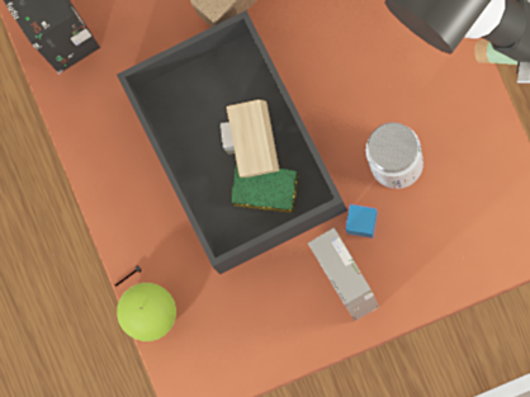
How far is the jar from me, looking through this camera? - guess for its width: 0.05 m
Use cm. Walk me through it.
Physical size ≈ 7.0 cm
Edge pixels: (369, 161), (420, 149)
Apparent size = √((420 − 369)² + (161 − 149)²) = 52 px
Focal length ≈ 1990 px
Depth = focal length × physical size / apparent size = 1990 × 7.0 / 52 = 267.9 cm
